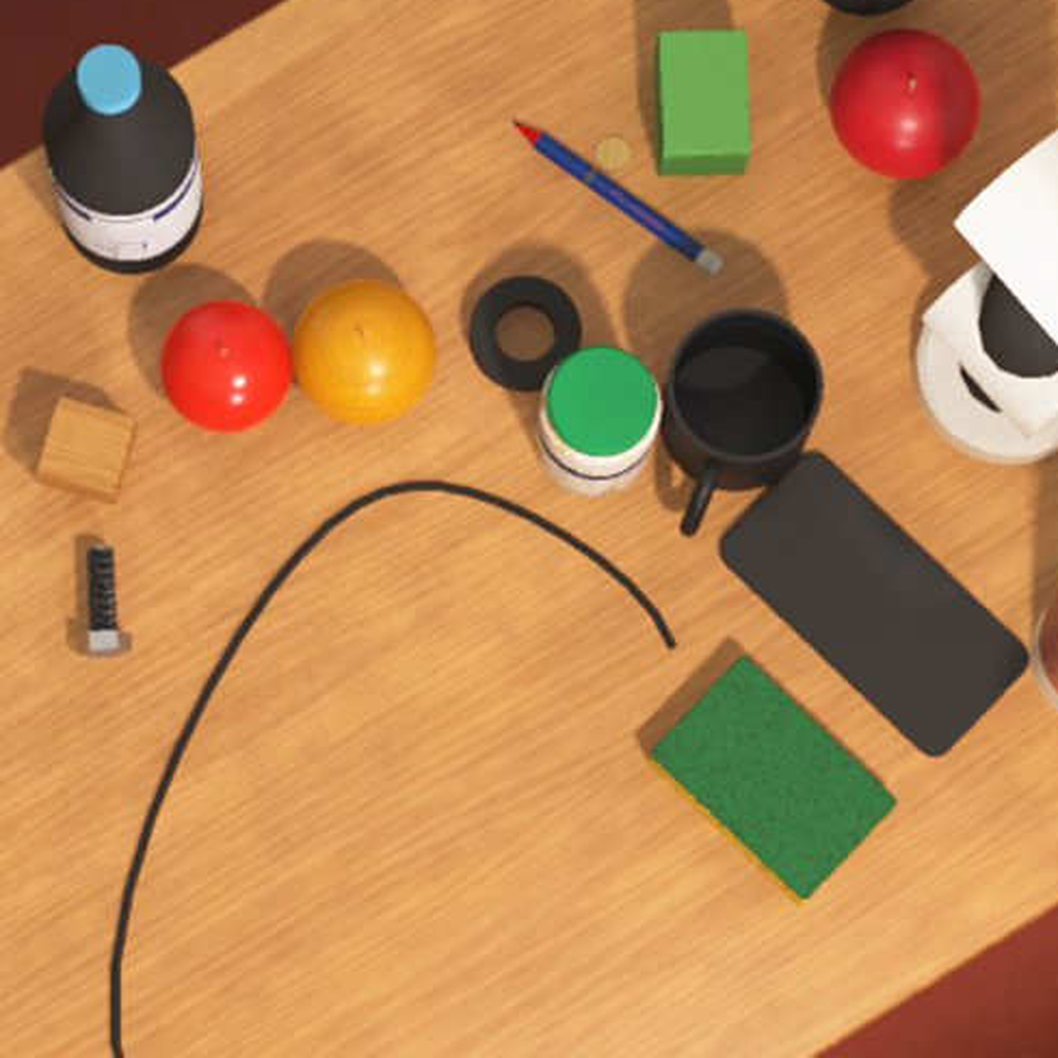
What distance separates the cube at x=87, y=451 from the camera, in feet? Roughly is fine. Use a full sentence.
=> The cube at x=87, y=451 sits 10 ft from the camera.
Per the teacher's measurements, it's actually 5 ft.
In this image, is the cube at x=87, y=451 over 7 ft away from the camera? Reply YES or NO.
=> NO.
